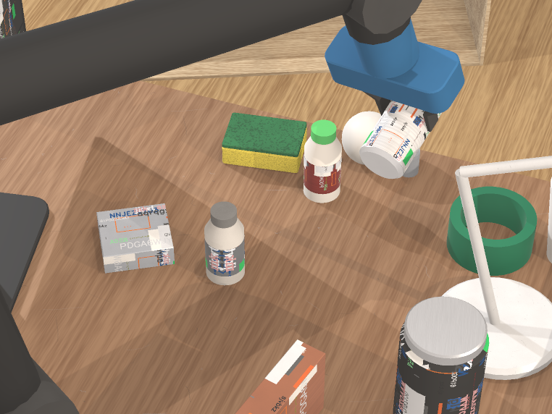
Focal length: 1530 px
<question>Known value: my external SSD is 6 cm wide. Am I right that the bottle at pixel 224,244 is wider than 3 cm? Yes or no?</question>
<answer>yes</answer>
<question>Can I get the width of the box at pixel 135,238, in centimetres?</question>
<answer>8 cm</answer>
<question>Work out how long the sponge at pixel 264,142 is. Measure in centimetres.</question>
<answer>10 cm</answer>
